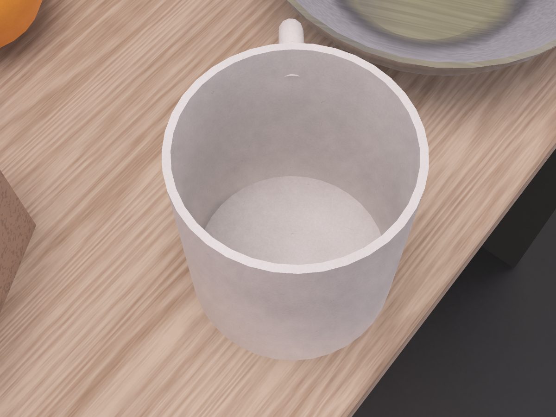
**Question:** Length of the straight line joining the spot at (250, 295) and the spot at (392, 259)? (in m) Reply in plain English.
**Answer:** About 0.05 metres apart.

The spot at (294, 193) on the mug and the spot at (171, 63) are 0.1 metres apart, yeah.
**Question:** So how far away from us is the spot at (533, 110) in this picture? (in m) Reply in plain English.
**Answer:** Depth: 0.39 metres.

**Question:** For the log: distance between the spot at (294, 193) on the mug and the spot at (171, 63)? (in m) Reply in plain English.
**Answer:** Using the given value, 0.1 metres.

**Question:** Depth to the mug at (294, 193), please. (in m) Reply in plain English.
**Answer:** The camera is 0.37 metres from the mug at (294, 193).

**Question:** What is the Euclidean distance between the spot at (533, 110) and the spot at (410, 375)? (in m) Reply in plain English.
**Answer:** It comes to 0.92 metres.

